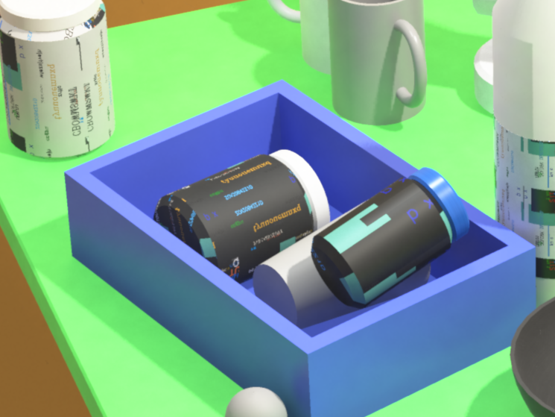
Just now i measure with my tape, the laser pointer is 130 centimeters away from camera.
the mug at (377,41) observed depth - 264 centimeters
